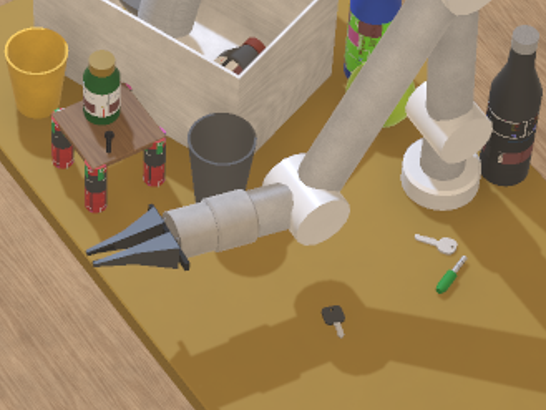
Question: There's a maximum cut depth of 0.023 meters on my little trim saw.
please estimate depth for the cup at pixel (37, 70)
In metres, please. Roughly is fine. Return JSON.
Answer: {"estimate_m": 3.5}

